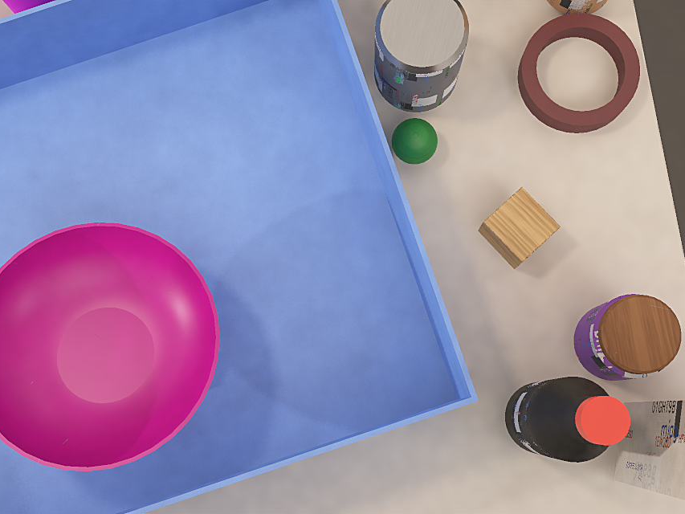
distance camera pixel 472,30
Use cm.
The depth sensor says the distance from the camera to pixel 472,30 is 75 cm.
75 cm

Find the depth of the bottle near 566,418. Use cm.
54.8 cm

